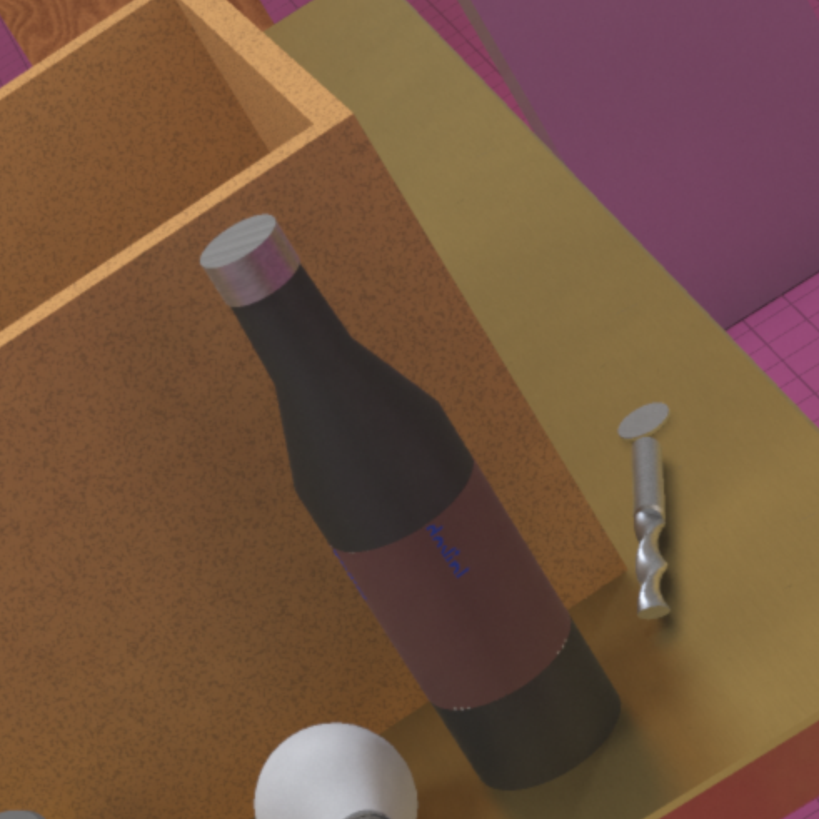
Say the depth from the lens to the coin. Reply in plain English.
The distance between the lens and the coin is 4.9 feet.
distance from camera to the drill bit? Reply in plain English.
The camera is separated from the drill bit by 4.7 feet.
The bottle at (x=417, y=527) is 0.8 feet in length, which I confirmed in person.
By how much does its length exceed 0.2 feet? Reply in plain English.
It works out to 0.6 feet.
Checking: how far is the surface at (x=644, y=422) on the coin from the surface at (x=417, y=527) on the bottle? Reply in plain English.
Going straight from the surface at (x=644, y=422) on the coin to the surface at (x=417, y=527) on the bottle covers 0.8 feet.
